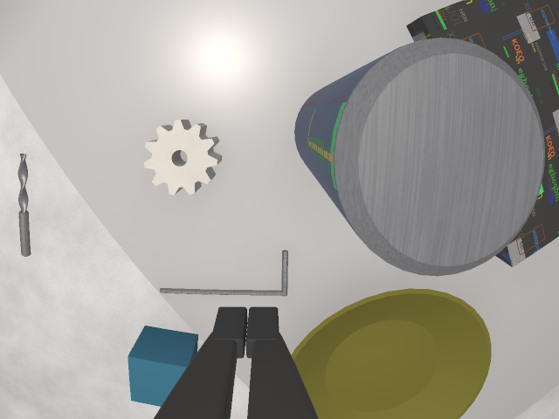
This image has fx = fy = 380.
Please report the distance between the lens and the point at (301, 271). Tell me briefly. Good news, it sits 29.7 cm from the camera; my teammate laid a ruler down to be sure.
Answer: 29.7 cm.
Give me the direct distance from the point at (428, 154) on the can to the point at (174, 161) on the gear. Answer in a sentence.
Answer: It comes to 19.2 cm.
